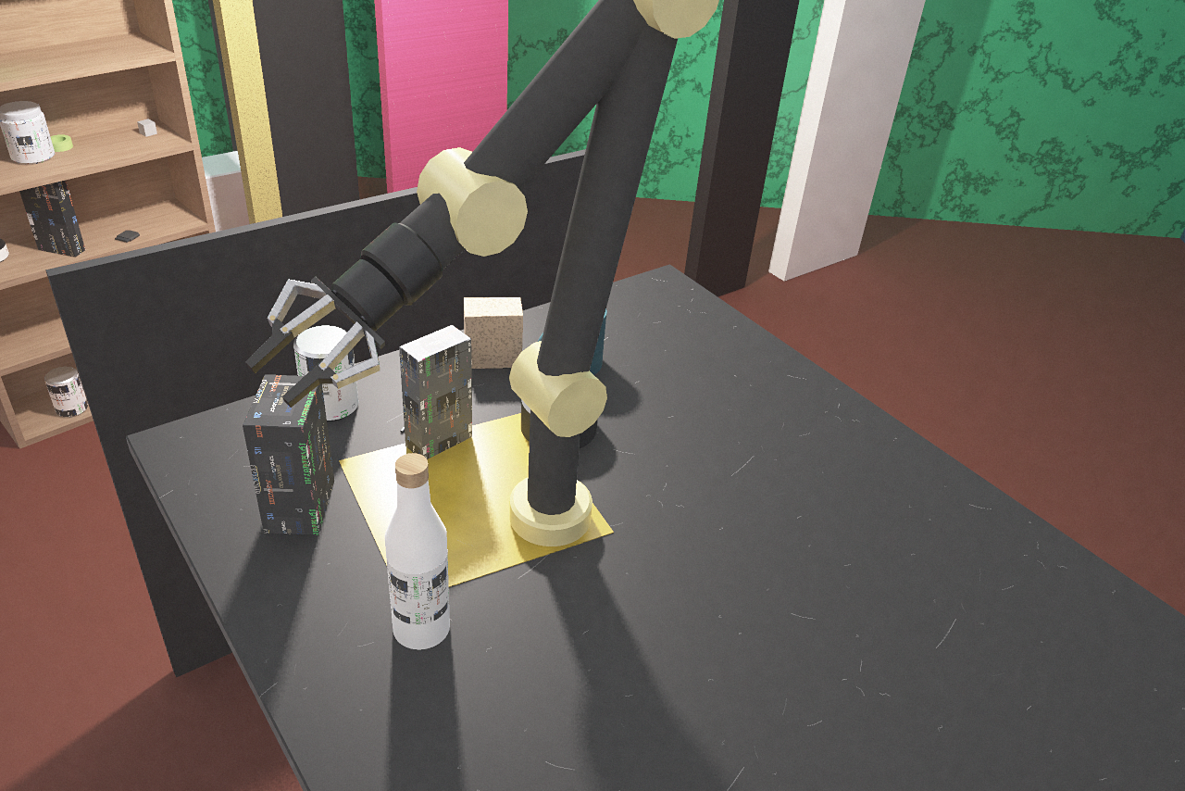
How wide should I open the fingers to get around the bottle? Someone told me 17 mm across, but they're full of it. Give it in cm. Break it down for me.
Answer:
Distance ≈ 91.7 cm
Edges: (386, 552), (446, 549)
Size in the image = √((446 - 386)² + (552 - 549)²) = 60 px
Focal length ≈ 950 px
Real size = distance · size in the image / focal length = 91.7 · 60 / 950 = 5.8 cm
